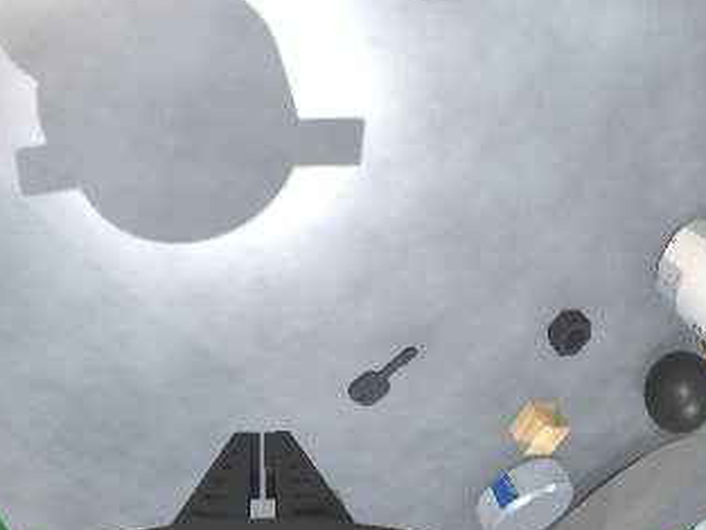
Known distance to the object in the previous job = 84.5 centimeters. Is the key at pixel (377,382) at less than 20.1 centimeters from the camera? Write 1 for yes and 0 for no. 0
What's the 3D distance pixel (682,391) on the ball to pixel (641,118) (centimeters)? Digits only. 20.2
